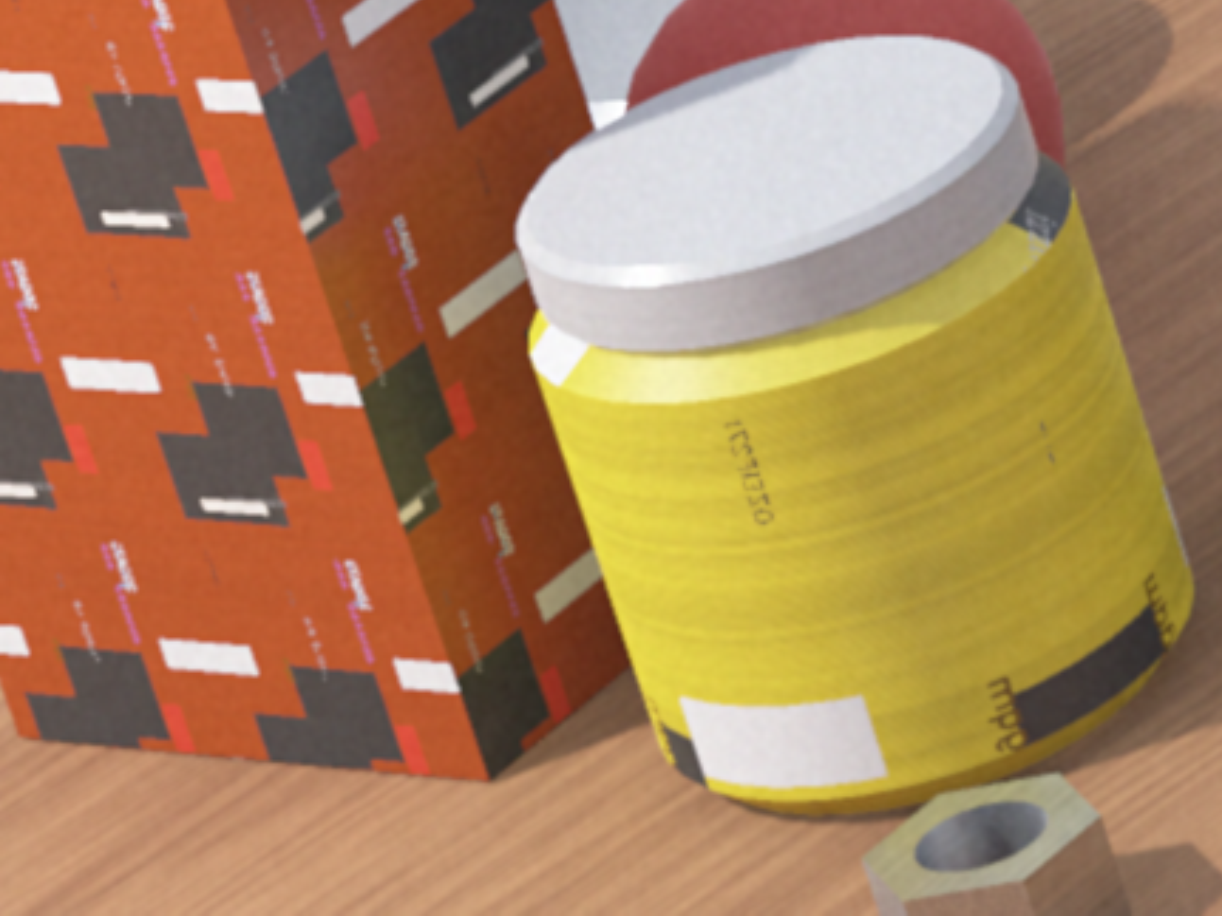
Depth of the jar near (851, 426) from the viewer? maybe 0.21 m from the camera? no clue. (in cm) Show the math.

Real span ≈ 12.0 cm
Edges: (733, 66), (973, 787)
Span in pixels = √((973 − 733)² + (787 − 66)²) = 760 px
Focal length ≈ 10730 px
Distance from the camera = focal length × real span / span in pixels = 10730 × 12.0 / 760 = 169.4 cm
